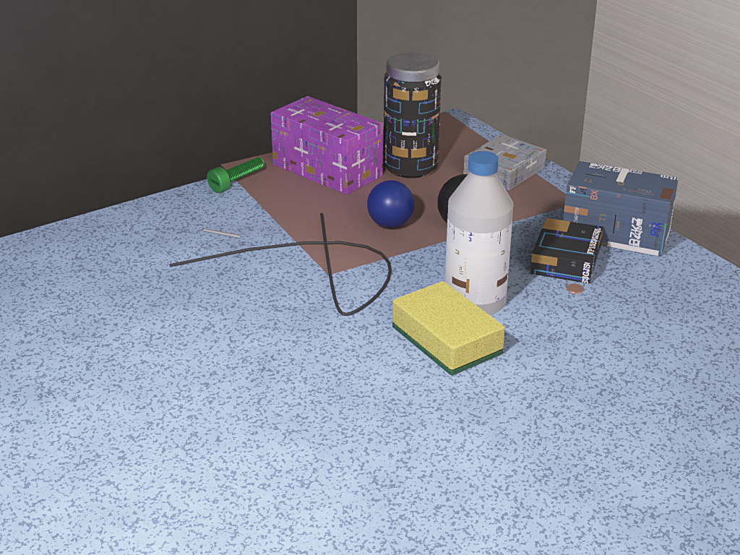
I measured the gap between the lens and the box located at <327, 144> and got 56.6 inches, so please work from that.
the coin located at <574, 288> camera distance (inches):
49.9
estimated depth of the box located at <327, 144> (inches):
56.6
